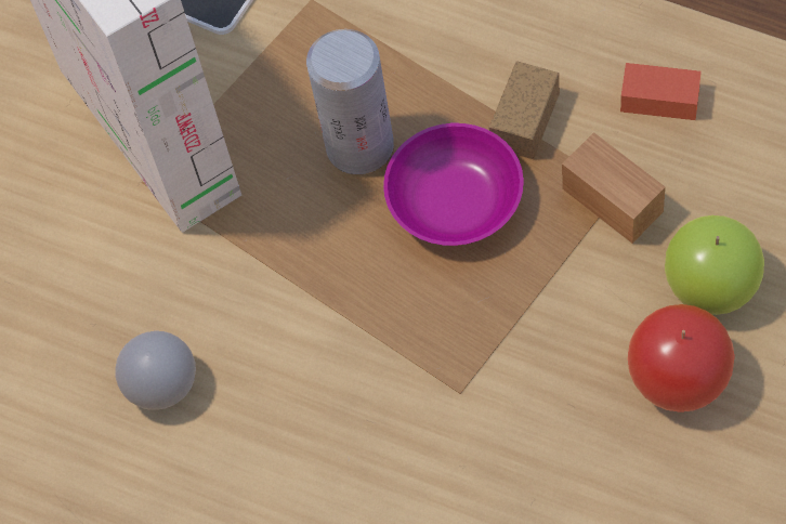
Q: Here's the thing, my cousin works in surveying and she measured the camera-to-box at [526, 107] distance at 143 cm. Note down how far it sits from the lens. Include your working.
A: Depth = 143.0 cm (your figure)
There's nothing to calculate: the depth is 143.0 cm.
